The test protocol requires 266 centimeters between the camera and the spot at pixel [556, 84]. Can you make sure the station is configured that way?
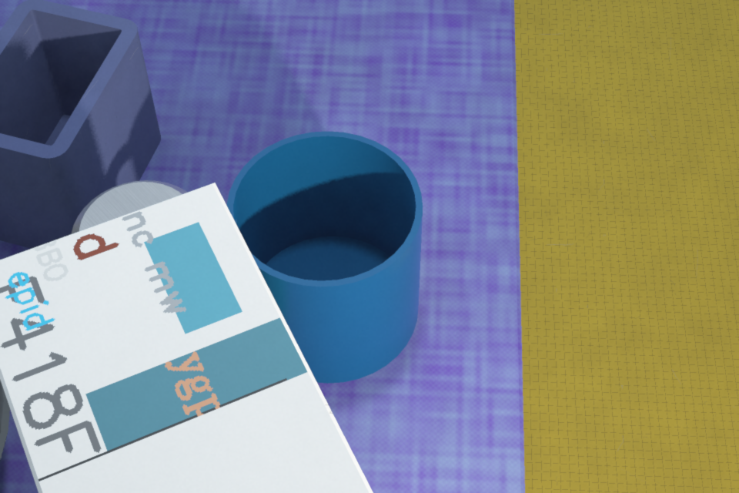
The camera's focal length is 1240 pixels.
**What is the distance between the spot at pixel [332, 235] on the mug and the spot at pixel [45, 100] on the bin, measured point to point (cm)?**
about 17.3 cm

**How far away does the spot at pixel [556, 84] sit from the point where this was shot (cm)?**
about 177.7 cm

